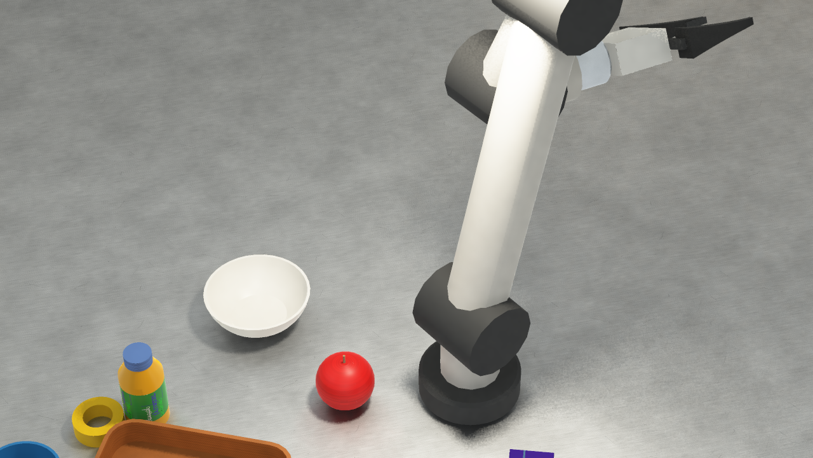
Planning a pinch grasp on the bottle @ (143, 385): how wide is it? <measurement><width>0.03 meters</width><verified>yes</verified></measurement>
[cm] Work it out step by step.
True size ≈ 3.0 cm (from the question)
No estimate is needed, so the answer is 3.0 cm.
